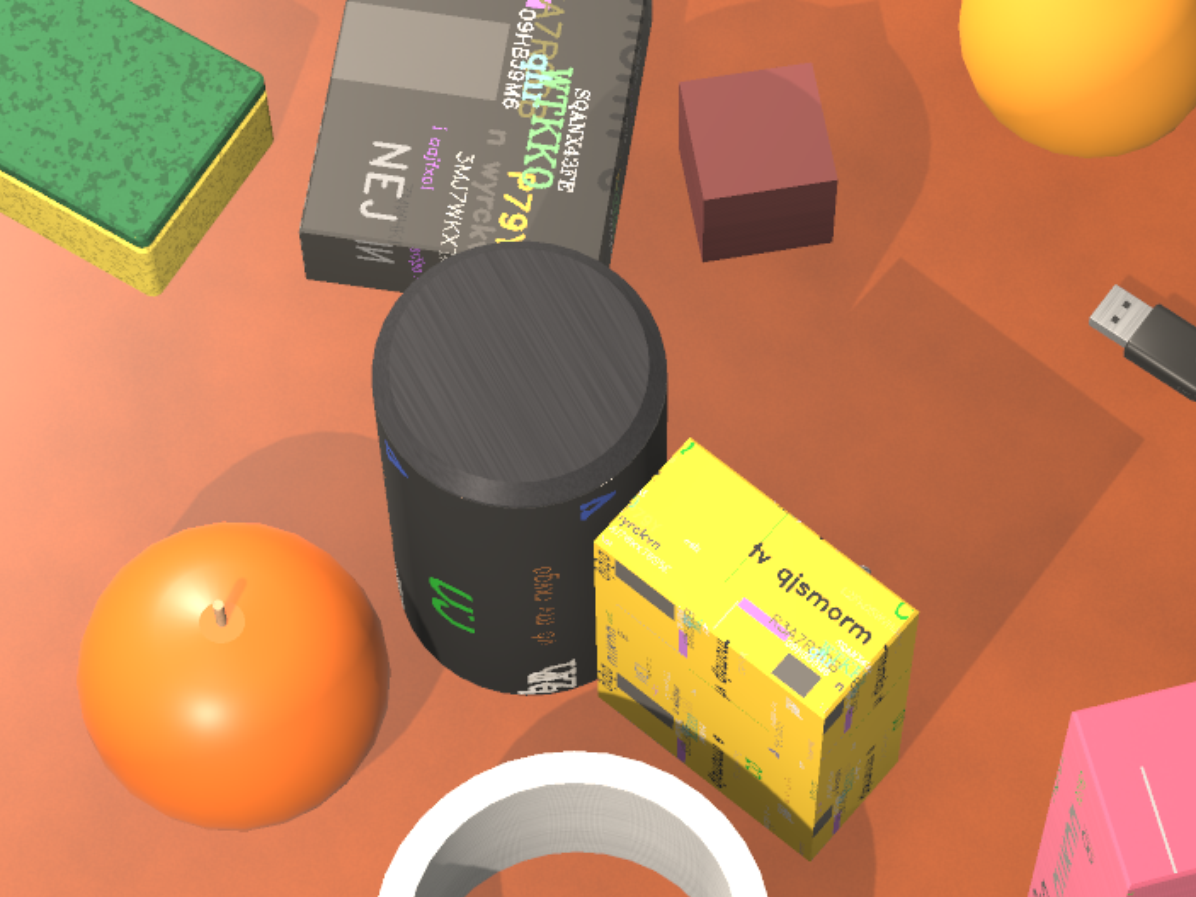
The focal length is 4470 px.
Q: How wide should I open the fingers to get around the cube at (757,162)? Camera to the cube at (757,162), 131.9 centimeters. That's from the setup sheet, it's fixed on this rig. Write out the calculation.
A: Distance = 131.9 cm (your figure)
Opposite edges: (684, 173), (830, 150)
Span in the image = sqrt((830 - 684)^2 + (173 - 150)^2) = 148 px
Real span = distance * span in the image / focal length = 131.9 * 148 / 4470 = 4.4 cm
